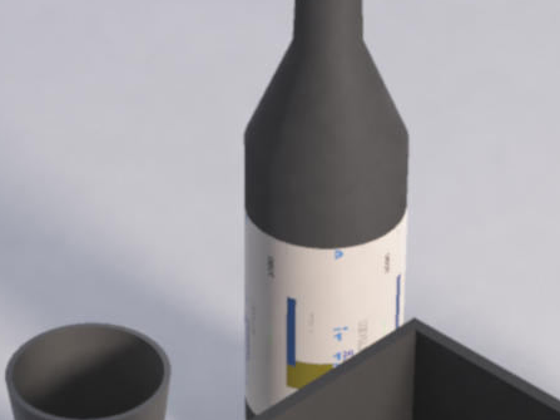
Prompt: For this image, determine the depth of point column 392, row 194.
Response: About 1.26 metres.

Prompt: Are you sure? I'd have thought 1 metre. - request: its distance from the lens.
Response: About 1.26 metres.

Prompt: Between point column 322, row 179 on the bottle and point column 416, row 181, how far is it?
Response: About 0.34 metres.

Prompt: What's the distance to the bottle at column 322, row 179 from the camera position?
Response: About 1.24 metres.

